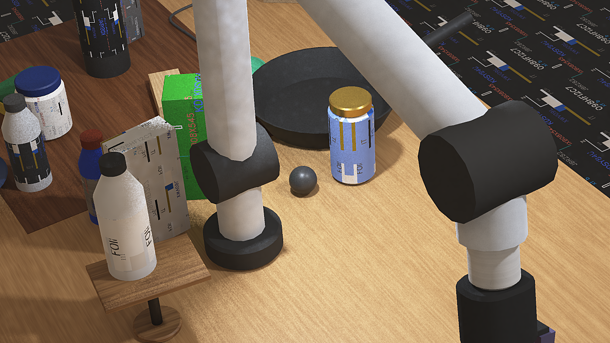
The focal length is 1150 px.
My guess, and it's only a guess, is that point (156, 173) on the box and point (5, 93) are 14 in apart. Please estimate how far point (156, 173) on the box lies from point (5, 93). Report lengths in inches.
Approx. 17.6 in.
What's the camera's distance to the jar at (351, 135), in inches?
Approx. 62 in.
